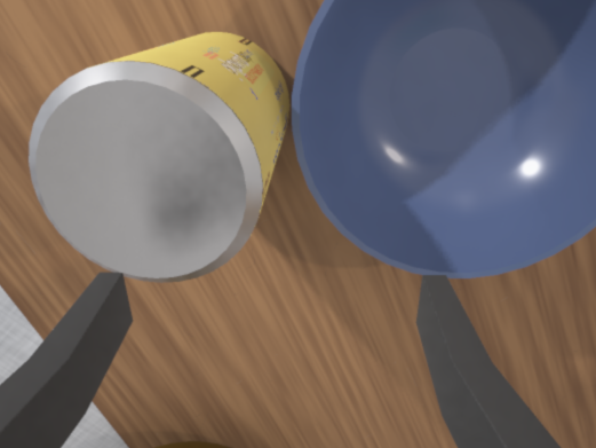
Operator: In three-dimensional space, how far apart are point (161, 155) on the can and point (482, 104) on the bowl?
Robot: 16.9 centimetres
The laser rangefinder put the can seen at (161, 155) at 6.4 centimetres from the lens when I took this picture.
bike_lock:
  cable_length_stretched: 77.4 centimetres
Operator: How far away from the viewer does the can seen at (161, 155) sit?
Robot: 6.4 centimetres
